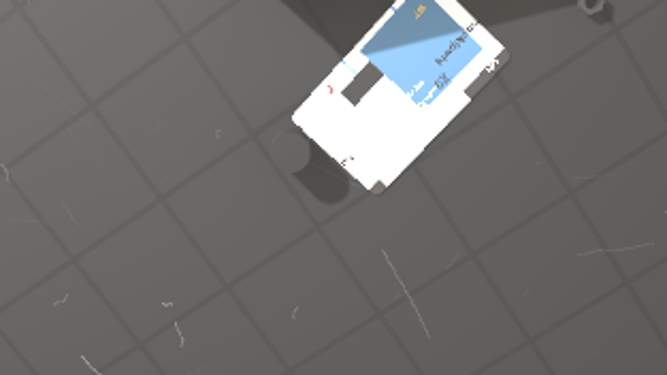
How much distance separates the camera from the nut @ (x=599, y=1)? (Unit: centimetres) 34
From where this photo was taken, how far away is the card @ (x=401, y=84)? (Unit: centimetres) 34.7
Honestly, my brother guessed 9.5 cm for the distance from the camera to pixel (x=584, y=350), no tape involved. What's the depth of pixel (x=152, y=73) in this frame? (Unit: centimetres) 34.2
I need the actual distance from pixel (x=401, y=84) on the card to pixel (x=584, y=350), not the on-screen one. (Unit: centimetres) 15.7
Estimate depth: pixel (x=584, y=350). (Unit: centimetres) 37.8
